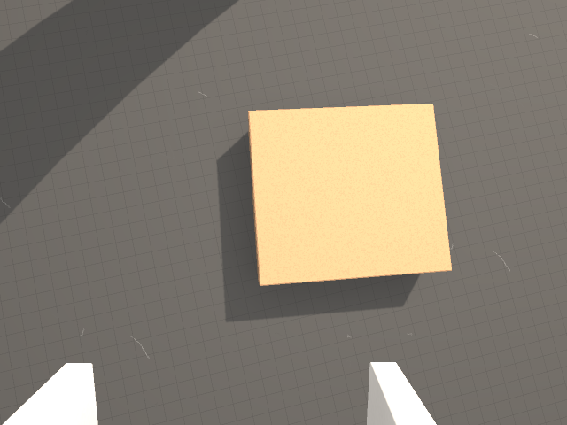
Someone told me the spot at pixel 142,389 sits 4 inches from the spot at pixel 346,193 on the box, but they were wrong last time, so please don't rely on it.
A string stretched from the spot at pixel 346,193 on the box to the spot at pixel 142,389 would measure 9 inches.
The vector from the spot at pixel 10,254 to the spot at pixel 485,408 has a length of 17 inches.
